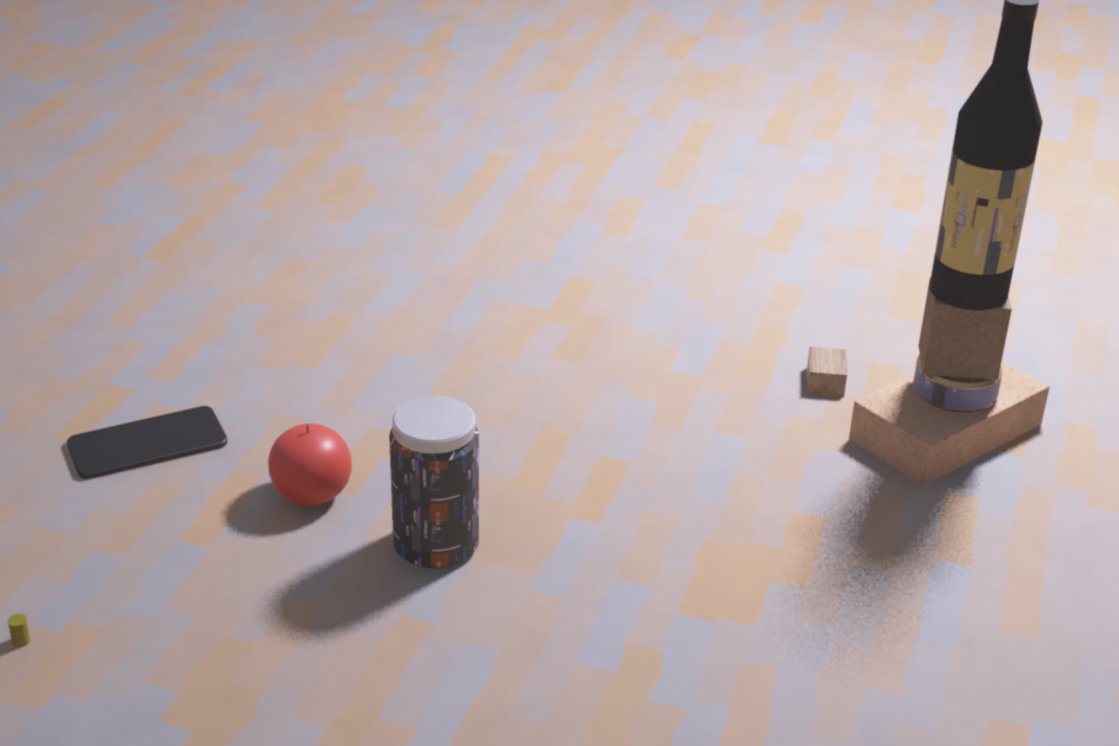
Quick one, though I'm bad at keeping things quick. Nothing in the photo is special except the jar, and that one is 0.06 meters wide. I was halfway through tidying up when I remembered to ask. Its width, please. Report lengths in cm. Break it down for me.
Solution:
True size = 6.0 cm (from the question)
Answer: 6.0 cm
